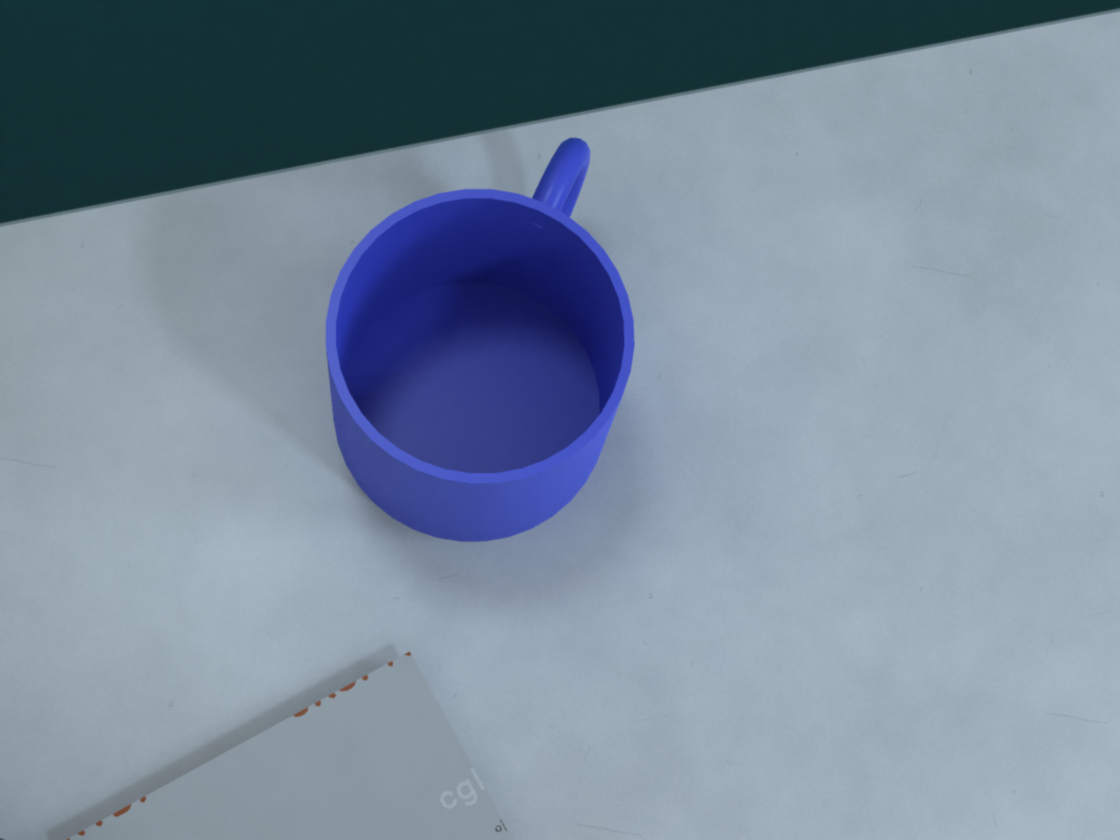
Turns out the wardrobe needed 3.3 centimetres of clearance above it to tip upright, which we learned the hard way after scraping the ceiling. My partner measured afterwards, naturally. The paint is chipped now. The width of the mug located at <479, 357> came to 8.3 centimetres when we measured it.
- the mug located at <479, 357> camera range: 62.7 centimetres
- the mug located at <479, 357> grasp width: 8.3 centimetres
